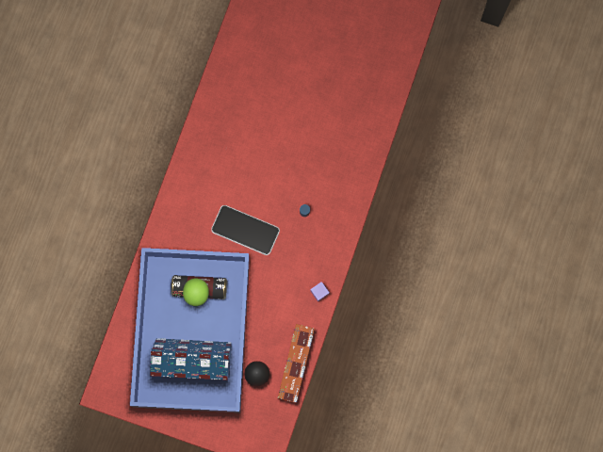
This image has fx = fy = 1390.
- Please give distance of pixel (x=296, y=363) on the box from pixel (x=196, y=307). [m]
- 0.28 m
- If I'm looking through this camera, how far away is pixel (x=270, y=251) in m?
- 3.43 m
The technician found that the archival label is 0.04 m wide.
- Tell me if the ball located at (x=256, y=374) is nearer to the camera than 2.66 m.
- no
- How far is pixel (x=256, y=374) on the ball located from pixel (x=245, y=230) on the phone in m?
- 0.37 m
